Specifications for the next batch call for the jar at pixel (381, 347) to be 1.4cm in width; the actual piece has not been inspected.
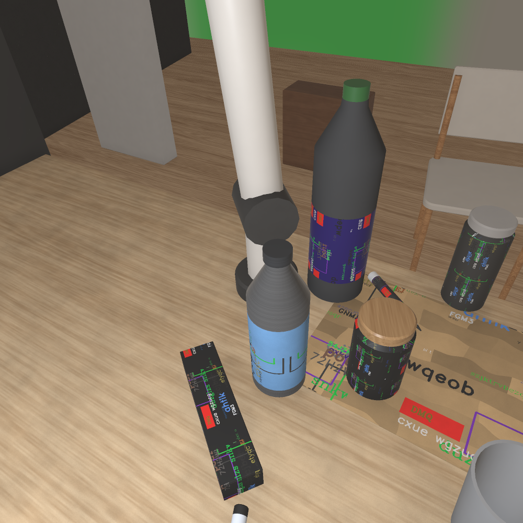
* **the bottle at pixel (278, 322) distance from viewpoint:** 43cm
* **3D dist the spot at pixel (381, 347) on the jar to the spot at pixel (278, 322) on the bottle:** 11.6cm
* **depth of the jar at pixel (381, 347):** 44.9cm
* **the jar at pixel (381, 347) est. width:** 6.4cm
